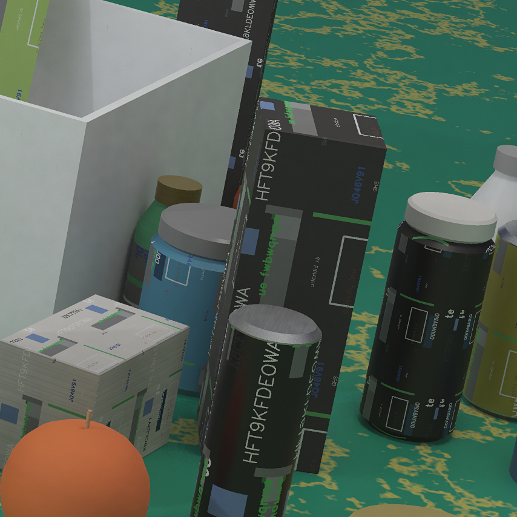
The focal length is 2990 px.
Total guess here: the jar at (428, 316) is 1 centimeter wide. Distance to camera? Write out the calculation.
Actual span ≈ 6.2 cm
Edge pixels: (380, 307), (476, 327)
Span in pixels = √((476 - 380)² + (327 - 307)²) = 98 px
Depth = focal length × actual span / span in pixels = 2990 × 6.2 / 98 = 189.2 cm
